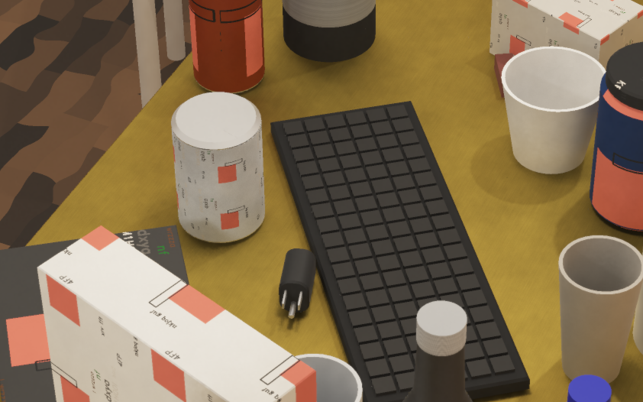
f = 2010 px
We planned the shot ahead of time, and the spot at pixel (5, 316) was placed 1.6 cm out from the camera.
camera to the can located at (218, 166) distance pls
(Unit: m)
Approximately 1.64 metres.
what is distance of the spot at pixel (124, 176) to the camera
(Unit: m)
Approximately 1.76 metres.
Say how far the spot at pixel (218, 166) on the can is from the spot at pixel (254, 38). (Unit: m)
Approximately 0.22 metres.
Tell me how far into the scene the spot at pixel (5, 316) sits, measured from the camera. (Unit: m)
Roughly 1.55 metres. The 1.6 cm figure must have the wrong number or unit.
